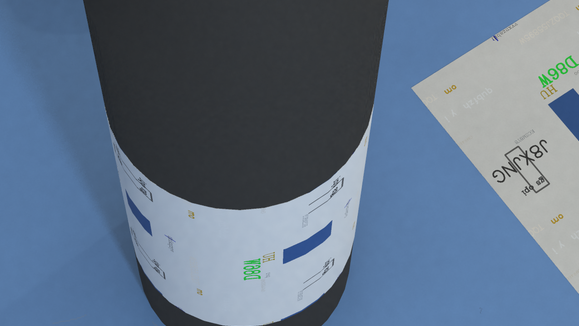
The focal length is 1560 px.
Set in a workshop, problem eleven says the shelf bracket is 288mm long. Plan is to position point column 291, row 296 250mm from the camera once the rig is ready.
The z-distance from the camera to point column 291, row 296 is 574mm.
